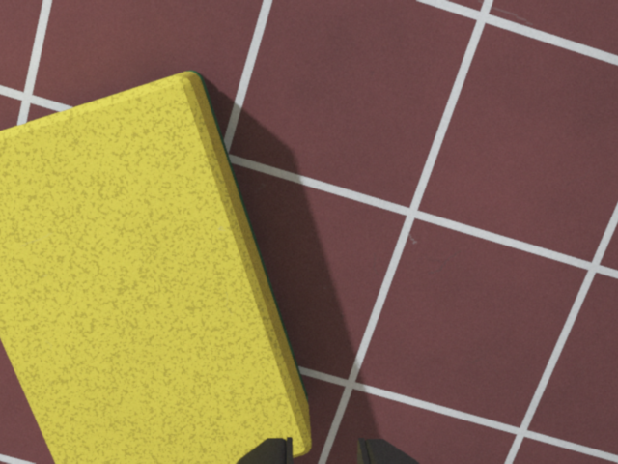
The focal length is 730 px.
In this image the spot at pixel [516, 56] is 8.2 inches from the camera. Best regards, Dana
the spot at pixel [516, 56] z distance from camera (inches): 8.2
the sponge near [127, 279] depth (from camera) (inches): 7.4
